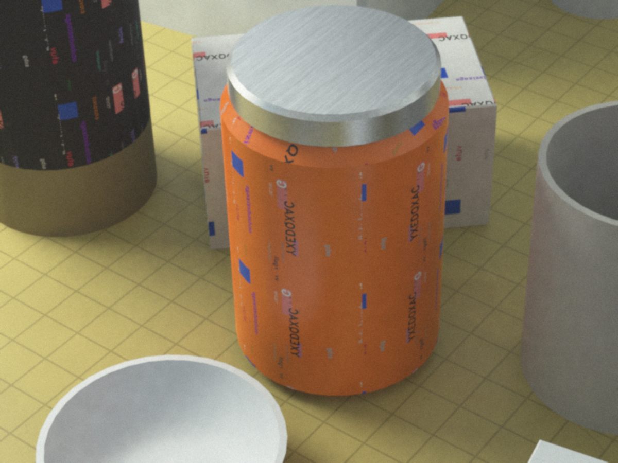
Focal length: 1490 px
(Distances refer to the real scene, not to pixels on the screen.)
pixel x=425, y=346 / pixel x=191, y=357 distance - 99 millimetres
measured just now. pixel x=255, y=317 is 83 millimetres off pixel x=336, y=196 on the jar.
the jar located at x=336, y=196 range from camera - 553 millimetres
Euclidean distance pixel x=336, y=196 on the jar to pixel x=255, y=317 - 83 millimetres
